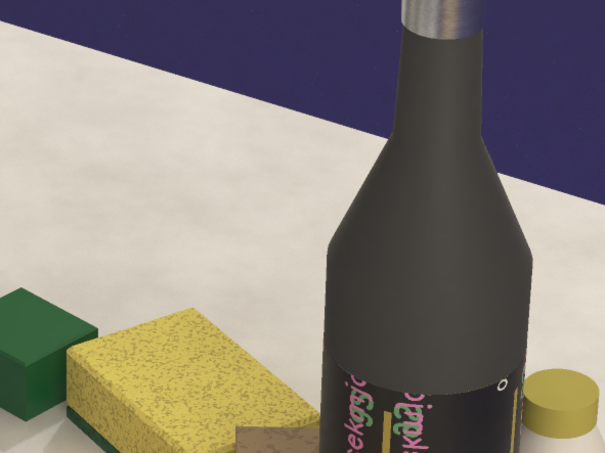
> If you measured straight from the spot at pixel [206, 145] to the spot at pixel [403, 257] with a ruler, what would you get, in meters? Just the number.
0.49
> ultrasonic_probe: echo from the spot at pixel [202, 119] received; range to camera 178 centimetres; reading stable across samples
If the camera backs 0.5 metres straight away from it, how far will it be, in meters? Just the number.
2.28
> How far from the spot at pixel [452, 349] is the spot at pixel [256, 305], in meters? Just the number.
0.34
